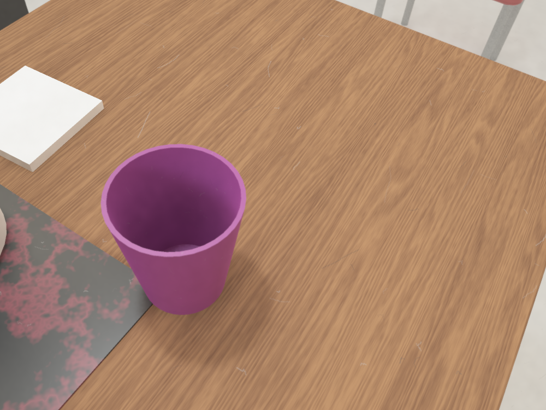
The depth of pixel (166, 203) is 38.4 centimetres.
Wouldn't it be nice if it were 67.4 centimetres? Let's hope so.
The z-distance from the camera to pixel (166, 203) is 38.4 centimetres.
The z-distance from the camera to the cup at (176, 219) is 39.8 centimetres.
